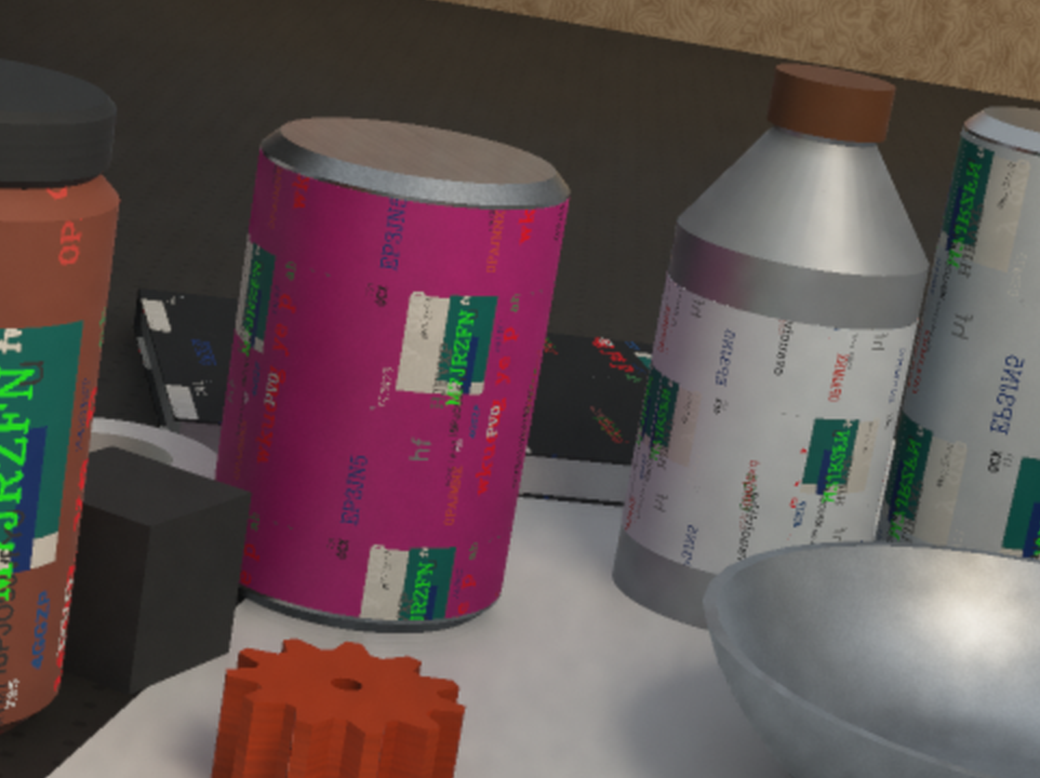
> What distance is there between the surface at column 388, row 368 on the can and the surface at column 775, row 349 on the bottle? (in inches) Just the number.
4
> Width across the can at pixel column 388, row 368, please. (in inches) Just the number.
2.8
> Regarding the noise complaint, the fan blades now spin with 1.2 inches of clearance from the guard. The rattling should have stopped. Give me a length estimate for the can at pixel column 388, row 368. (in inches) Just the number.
4.9
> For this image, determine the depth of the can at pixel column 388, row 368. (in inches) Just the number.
25
